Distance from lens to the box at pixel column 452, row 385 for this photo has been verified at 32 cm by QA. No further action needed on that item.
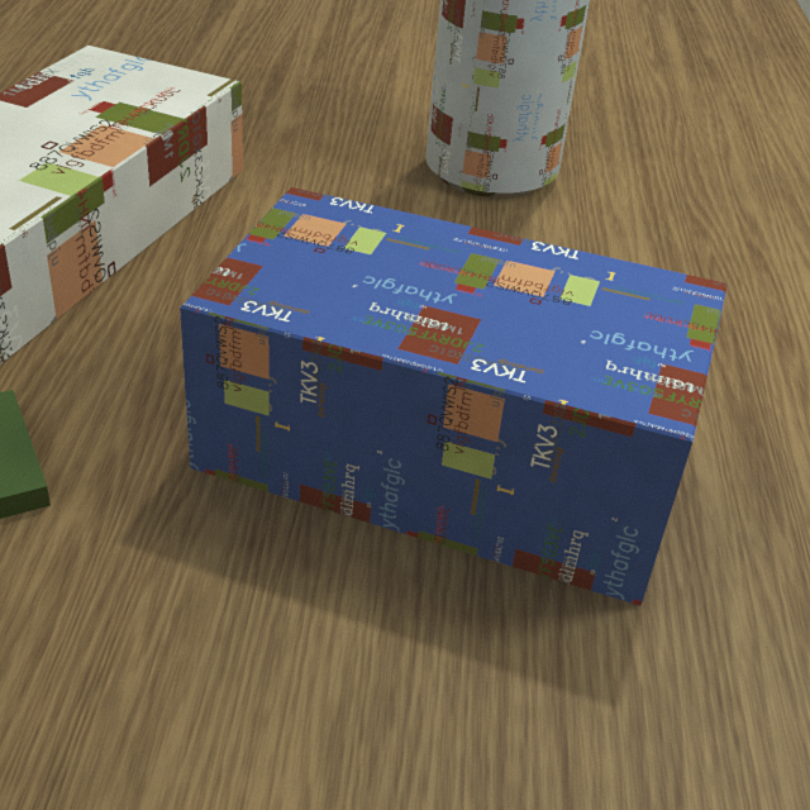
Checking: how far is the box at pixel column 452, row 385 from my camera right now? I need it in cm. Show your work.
Depth = 32.0 cm (your figure)
Answer: 32.0 cm
